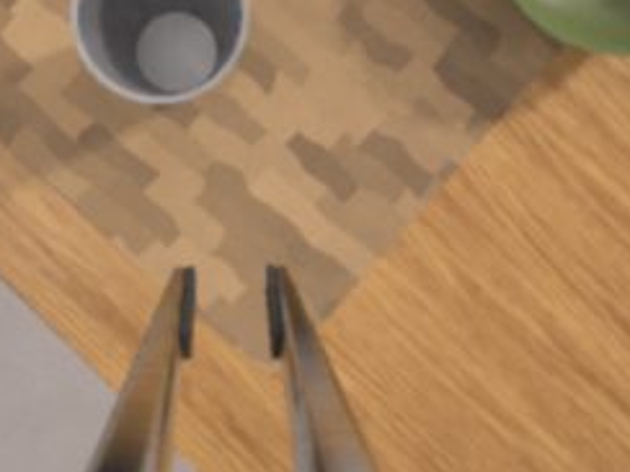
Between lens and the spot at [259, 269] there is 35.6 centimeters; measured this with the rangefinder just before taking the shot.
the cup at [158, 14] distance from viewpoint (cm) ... 30.8
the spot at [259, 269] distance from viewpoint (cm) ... 35.6
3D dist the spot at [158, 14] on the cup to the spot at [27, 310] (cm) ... 109.3
